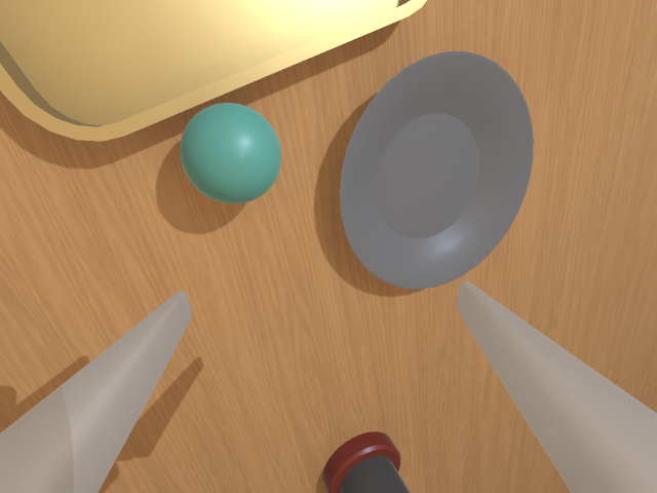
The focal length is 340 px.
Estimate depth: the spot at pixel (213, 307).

~25.5 cm

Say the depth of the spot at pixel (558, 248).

~38.8 cm

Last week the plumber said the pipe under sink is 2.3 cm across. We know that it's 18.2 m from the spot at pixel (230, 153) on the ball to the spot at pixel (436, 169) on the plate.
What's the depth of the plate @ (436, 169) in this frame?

~28.3 cm

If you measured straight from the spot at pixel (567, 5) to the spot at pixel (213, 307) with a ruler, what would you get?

~38 cm

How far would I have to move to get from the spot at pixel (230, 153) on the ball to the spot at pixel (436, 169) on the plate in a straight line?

About 18.2 cm, going by the photo. Is 18.2 m a typo?

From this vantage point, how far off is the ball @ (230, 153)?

~17 cm

